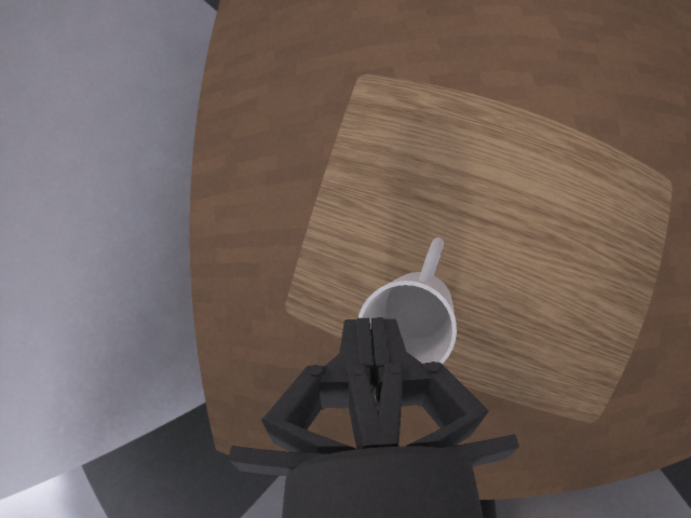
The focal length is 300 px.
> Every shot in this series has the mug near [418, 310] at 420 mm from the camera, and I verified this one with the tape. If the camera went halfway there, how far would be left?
210 mm
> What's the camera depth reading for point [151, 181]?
693 mm
